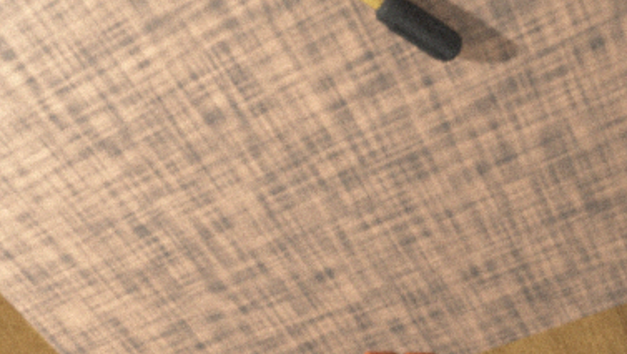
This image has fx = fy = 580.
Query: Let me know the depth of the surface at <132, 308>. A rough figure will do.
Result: roughly 41 cm
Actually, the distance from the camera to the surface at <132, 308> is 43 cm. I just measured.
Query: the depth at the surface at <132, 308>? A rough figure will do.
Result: 43 cm
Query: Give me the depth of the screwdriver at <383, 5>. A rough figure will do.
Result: roughly 29 cm
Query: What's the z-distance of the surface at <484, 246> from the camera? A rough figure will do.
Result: roughly 39 cm
